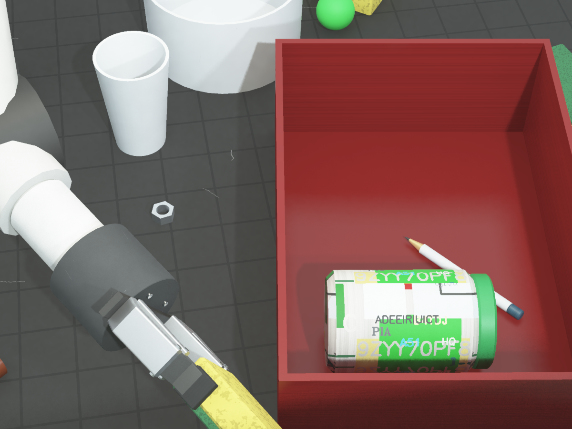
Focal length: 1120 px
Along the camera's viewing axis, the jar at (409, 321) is 89 centimeters out.
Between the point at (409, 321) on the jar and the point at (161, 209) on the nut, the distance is 29 centimeters.
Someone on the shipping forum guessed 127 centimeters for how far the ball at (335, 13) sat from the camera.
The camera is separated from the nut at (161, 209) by 107 centimeters.
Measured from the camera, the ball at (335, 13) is 122 centimeters away.
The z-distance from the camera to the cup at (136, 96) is 105 centimeters.
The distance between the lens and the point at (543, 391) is 82 centimeters.
